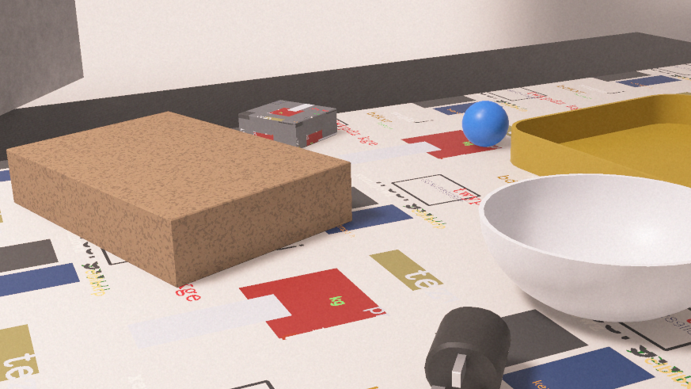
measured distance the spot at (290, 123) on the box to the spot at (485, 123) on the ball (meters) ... 0.181
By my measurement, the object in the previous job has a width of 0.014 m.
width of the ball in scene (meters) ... 0.041
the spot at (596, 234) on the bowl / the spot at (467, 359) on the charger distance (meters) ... 0.2
